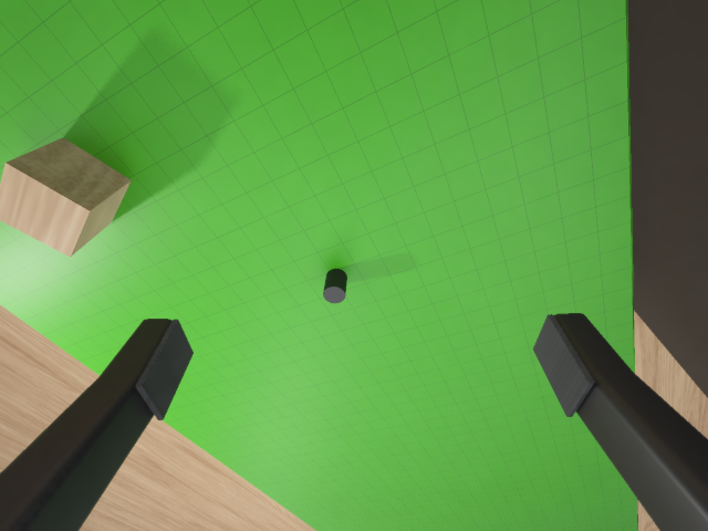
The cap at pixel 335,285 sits 10 inches from the camera.
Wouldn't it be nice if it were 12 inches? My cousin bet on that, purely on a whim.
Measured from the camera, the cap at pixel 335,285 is 10 inches away.
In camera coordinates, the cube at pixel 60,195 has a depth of 8 inches.
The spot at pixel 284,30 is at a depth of 7 inches.
